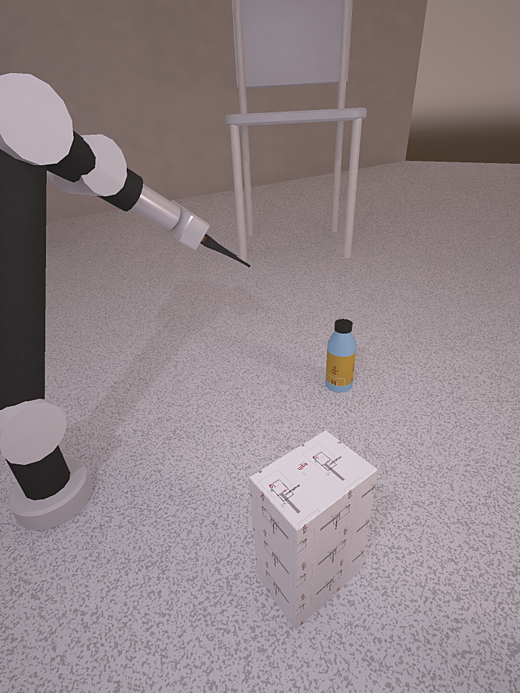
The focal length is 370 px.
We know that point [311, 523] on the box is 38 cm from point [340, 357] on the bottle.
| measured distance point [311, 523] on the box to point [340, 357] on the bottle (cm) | 38 |
